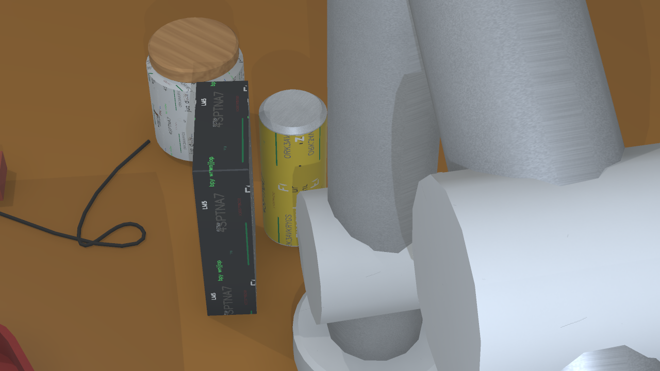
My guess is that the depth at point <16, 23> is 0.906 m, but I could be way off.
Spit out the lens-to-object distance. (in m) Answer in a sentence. It's about 1.116 m away.
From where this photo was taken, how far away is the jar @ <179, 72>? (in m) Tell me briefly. Somewhere near 0.894 m.
